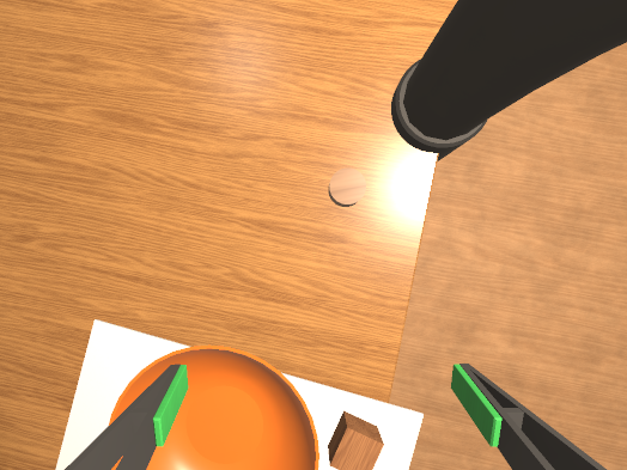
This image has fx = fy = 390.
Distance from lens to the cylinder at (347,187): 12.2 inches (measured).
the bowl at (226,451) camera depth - 12.3 inches
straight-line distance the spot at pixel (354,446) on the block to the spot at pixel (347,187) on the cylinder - 7.8 inches
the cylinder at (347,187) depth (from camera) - 12.2 inches
